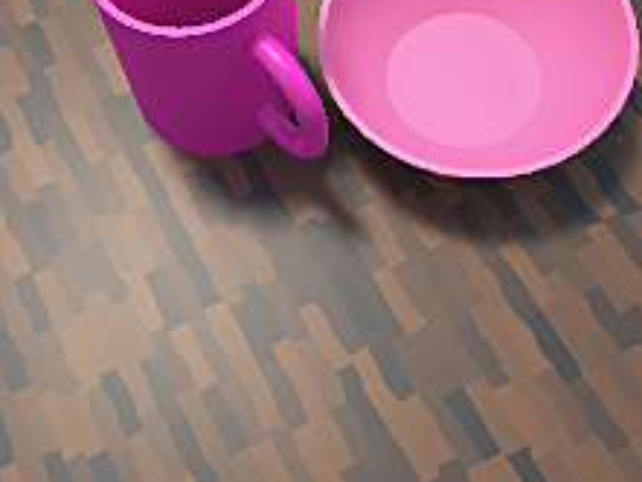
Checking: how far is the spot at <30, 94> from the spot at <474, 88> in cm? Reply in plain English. I'd say 19.6 cm.
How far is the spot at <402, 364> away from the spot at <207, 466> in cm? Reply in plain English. About 8.4 cm.
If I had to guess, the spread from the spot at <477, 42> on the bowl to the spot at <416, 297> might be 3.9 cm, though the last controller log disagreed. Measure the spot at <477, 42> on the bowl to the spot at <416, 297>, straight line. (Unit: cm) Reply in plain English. About 11.7 cm, straight-line.
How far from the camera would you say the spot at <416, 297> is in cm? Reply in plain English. 37.3 cm or so.
